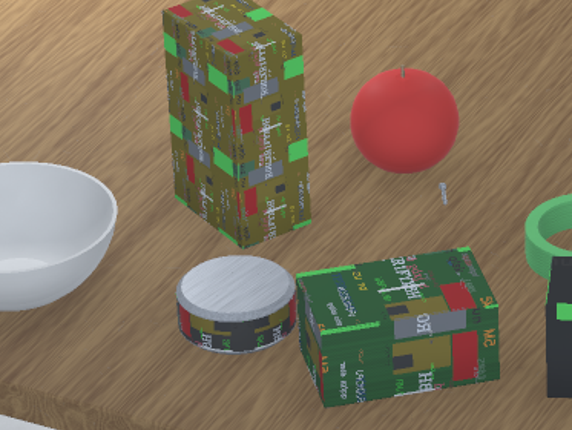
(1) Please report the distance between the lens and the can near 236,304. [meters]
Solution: 2.86 meters
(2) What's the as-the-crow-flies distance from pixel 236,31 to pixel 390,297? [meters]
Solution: 0.26 meters
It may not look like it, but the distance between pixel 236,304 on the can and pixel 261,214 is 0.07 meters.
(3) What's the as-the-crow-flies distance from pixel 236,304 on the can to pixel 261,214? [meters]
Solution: 0.07 meters
